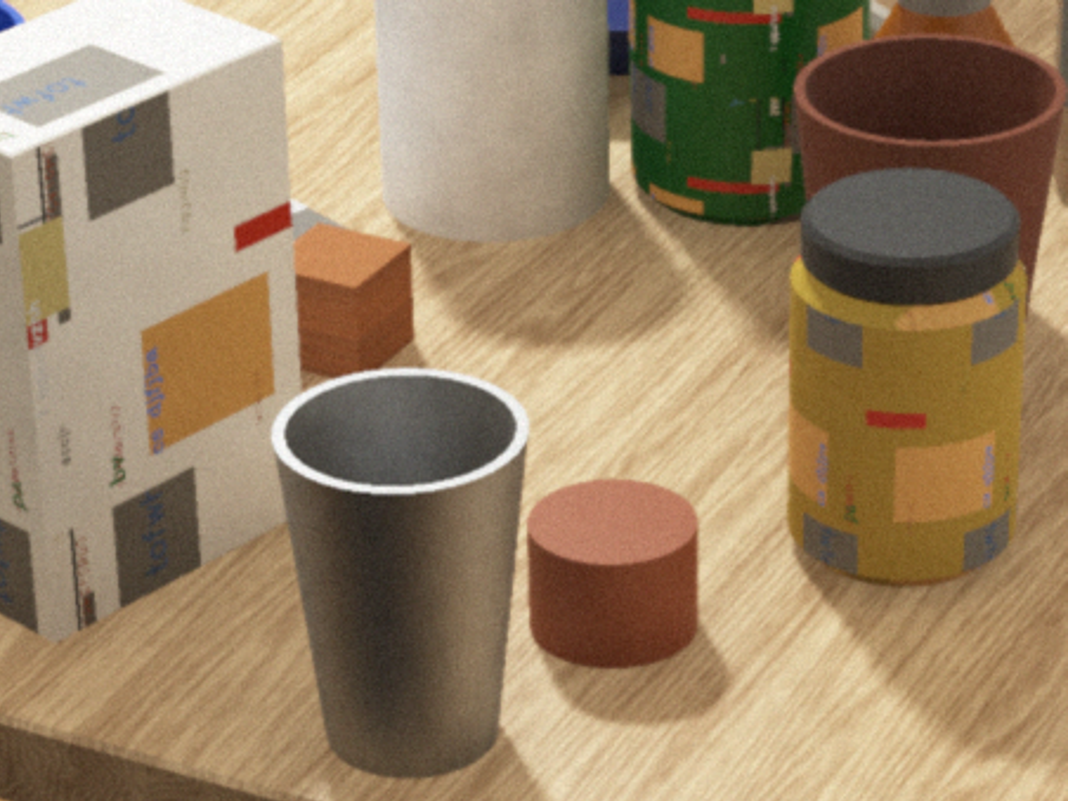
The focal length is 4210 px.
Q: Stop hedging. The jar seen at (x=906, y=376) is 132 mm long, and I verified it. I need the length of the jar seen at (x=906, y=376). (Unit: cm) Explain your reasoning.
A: Real size = 13.2 cm (as stated)
So the length is 13.2 cm.
